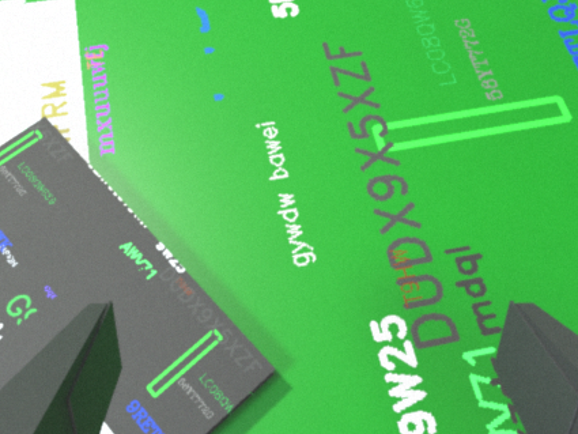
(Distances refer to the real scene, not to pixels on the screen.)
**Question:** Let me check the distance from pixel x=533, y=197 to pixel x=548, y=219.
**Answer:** 1.2 cm

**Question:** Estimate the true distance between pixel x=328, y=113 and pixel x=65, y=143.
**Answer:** 12.1 cm

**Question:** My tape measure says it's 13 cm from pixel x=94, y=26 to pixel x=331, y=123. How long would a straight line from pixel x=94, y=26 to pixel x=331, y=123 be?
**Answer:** 13 cm

